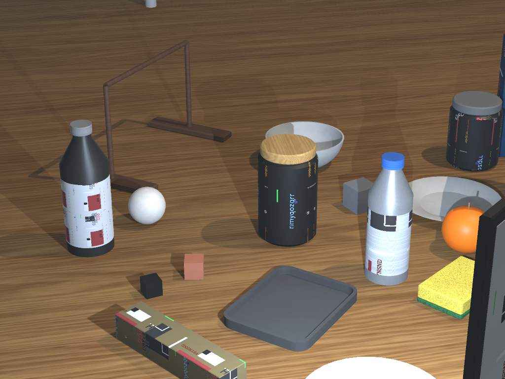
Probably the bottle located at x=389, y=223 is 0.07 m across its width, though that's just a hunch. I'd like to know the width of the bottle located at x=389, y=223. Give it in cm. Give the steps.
Distance ~ 140.5 cm
Endpoints: (367, 217), (411, 220)
Size in the image = sqrt((411 - 367)**2 + (220 - 217)**2) = 44 px
Focal length ~ 1040 px
Actual size = distance * size in the image / focal length = 140.5 * 44 / 1040 = 5.9 cm
